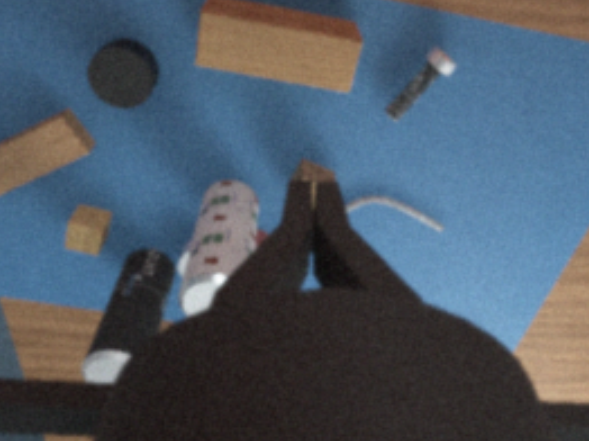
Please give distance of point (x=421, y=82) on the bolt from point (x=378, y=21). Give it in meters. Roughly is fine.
0.06m

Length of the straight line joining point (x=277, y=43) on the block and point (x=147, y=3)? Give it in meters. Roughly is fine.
0.12m

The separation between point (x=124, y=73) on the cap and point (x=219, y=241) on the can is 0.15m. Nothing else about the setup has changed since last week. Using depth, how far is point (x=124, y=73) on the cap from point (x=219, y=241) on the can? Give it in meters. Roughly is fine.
0.15m

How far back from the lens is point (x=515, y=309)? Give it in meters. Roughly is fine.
0.58m

